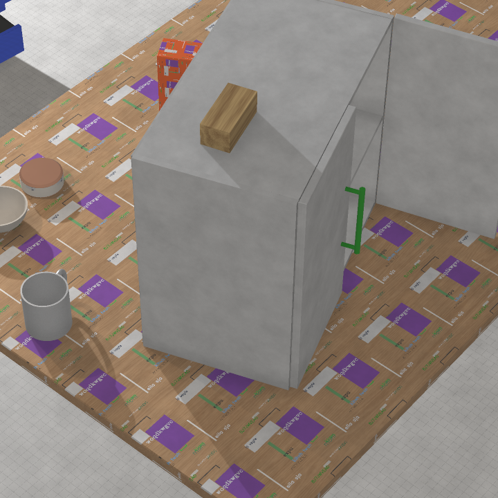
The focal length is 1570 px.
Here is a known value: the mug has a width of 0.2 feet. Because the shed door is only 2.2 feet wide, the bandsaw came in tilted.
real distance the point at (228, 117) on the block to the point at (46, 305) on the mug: 1.5 feet
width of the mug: 0.2 feet
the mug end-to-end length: 0.3 feet
